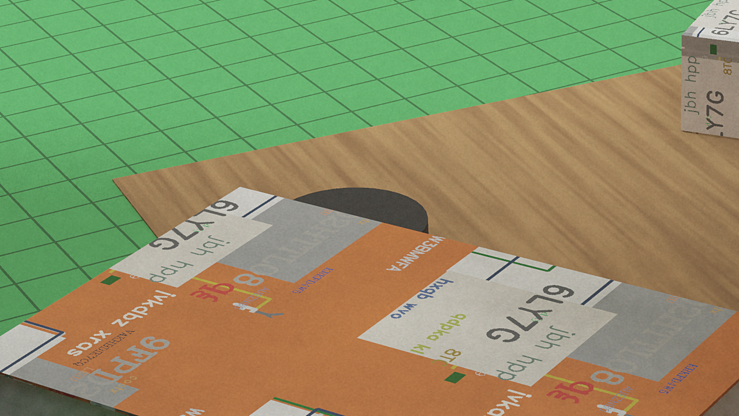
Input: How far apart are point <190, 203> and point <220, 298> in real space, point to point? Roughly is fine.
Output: Approx. 14 centimetres
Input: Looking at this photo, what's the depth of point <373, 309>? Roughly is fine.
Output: Approx. 72 centimetres
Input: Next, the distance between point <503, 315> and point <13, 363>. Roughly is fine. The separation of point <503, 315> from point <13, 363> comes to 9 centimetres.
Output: 9 centimetres
